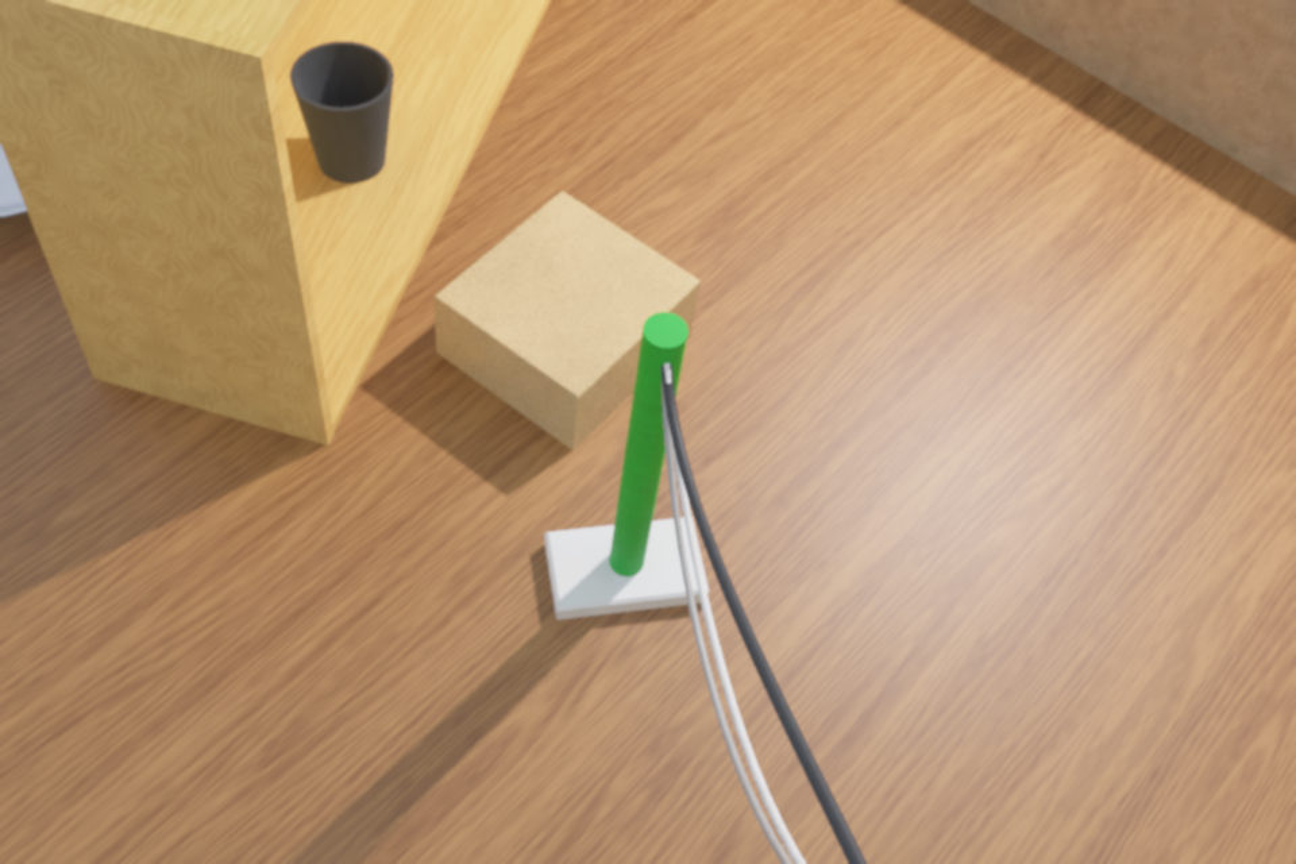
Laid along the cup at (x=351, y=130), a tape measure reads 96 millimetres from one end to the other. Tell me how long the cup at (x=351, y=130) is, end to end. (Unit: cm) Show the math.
True size = 9.6 cm (your figure)
Answer: 9.6 cm
